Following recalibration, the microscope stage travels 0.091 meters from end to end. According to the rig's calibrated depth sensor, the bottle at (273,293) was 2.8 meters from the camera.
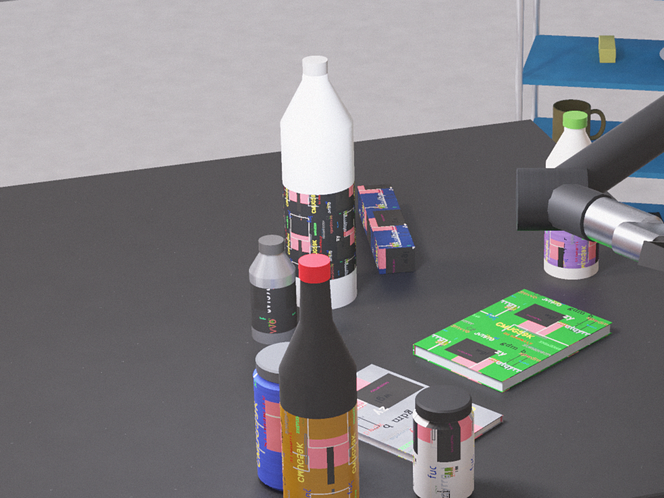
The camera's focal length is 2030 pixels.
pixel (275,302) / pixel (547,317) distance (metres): 0.38
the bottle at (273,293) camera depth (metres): 2.8
